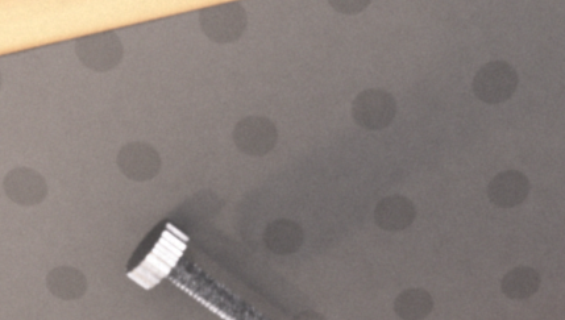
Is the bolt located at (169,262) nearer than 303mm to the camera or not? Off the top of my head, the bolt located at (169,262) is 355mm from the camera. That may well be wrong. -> yes
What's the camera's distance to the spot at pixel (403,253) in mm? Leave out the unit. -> 166
